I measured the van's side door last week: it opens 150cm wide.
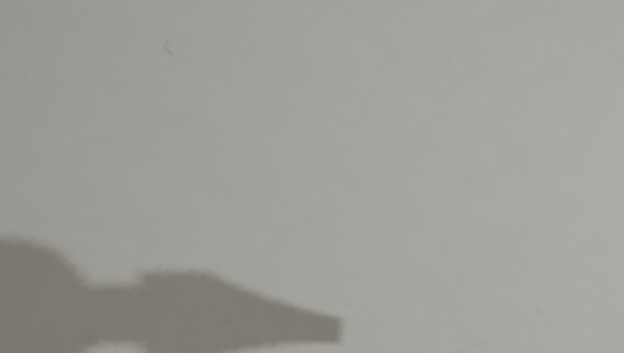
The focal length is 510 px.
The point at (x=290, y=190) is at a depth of 16cm.
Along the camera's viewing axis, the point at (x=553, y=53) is 14cm out.
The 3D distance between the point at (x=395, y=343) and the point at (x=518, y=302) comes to 4cm.
